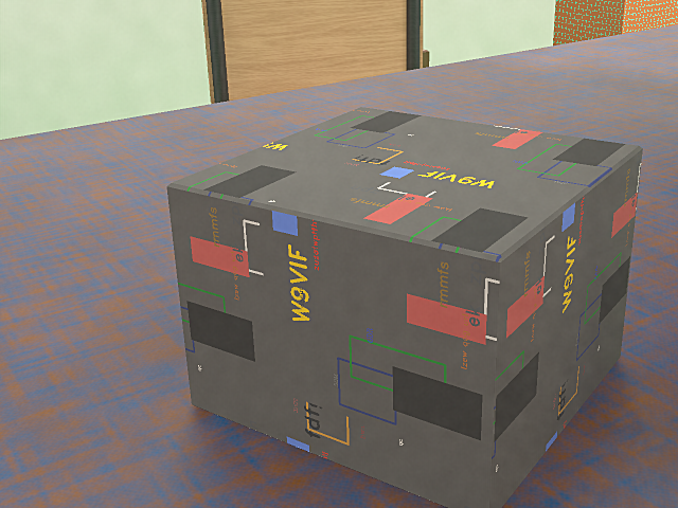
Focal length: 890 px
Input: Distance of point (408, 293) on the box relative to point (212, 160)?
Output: 268 mm
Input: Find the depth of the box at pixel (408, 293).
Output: 178 mm
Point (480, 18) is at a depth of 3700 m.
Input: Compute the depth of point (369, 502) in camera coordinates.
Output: 196 mm
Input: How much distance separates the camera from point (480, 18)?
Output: Roughly 3661 mm. The 3700 m figure must have the wrong number or unit.
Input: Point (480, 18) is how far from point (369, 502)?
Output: 3657 mm
